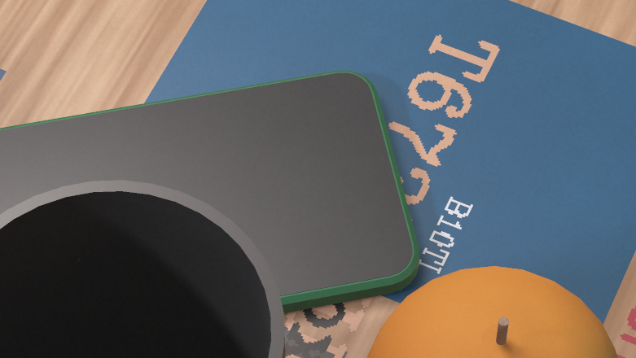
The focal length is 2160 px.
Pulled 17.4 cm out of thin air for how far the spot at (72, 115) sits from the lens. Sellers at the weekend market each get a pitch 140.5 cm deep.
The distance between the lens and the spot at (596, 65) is 64.6 cm.
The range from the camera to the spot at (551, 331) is 53 cm.
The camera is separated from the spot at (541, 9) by 65.7 cm.
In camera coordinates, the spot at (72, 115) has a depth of 62.9 cm.
